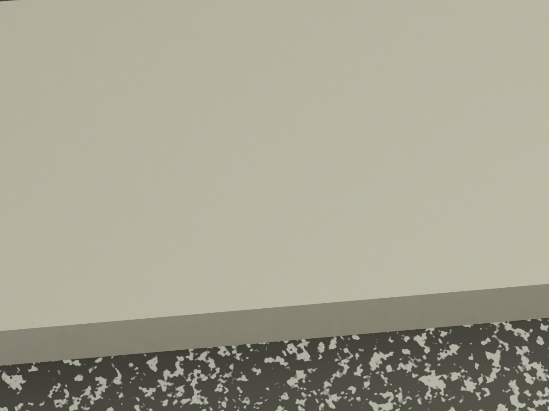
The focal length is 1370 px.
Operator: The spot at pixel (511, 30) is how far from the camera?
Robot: 56.6 centimetres
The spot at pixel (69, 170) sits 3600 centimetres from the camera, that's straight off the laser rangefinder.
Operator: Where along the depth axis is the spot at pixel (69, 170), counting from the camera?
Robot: About 53 centimetres, going by the photo. Is 3600 centimetres a typo?
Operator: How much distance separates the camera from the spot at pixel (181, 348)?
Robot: 52.4 centimetres
